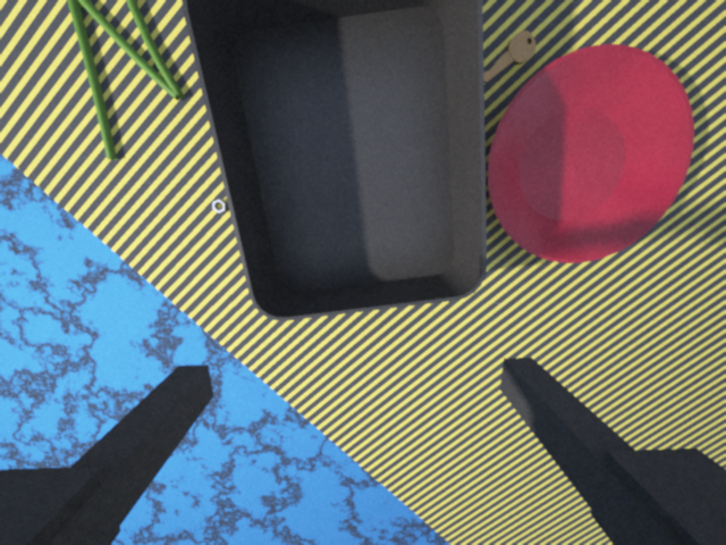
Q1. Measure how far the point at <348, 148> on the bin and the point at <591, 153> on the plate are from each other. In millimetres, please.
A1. 198 millimeters.

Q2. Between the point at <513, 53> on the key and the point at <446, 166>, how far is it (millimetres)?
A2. 92 millimeters.

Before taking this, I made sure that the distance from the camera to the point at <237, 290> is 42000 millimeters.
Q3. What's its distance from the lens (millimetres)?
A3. 42000 millimeters can't be right. It looks like about 256 millimeters.

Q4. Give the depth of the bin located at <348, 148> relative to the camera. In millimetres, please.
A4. 226 millimeters.

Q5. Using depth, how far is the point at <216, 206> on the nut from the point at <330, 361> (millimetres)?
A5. 175 millimeters.

